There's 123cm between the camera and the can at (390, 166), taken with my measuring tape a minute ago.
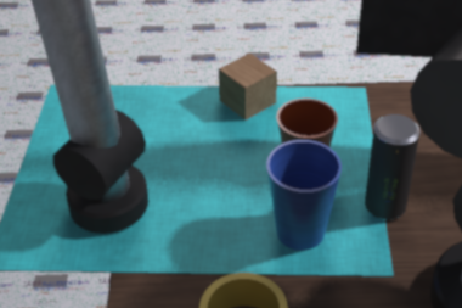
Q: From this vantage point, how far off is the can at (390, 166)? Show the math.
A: Distance ~ 123.0 cm (given)
No estimate is needed, so the answer is 123.0 cm.
